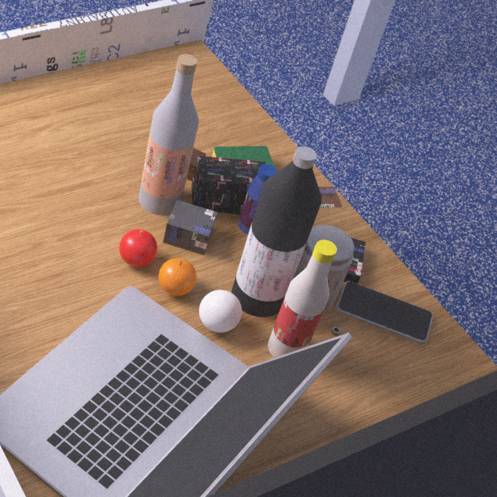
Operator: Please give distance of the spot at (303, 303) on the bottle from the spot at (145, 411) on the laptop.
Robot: Measured in 3D, the distance from the spot at (303, 303) on the bottle to the spot at (145, 411) on the laptop is 0.28 m.
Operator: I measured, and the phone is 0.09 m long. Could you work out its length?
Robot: The span of the phone along its longest direction is 0.09 m.
